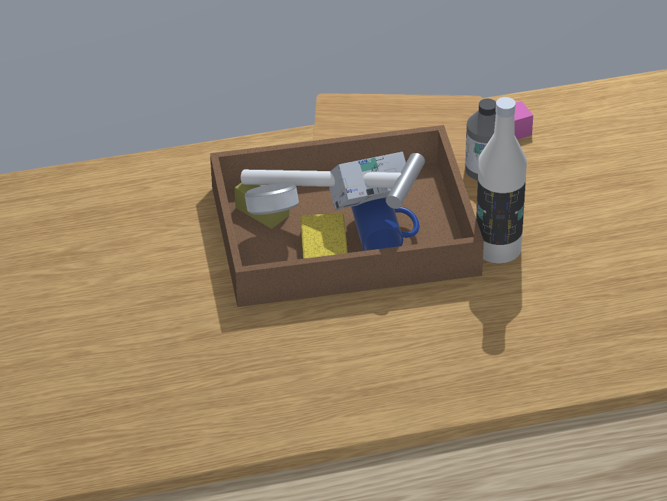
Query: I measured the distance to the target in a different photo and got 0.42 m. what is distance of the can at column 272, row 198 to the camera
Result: 3.58 m.
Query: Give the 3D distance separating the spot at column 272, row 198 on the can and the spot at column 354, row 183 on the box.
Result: 0.14 m.
